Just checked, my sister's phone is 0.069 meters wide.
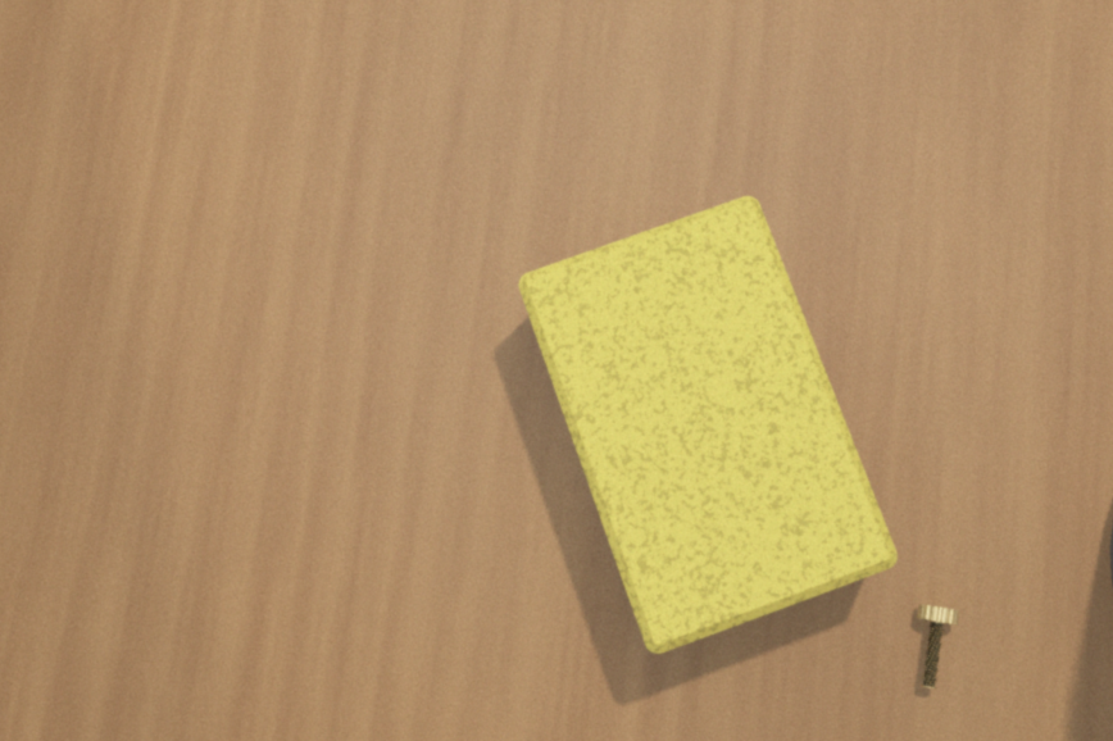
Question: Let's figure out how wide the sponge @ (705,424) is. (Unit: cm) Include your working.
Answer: Depth: about 29.0 cm
Opposite edges: (582, 467), (826, 376)
Span in pixels = sqrt((826 - 582)^2 + (467 - 376)^2) = 260 px
Focal length: about 1320 px
Physical span = depth * span in pixels / focal length = 29.0 * 260 / 1320 = 5.7 cm
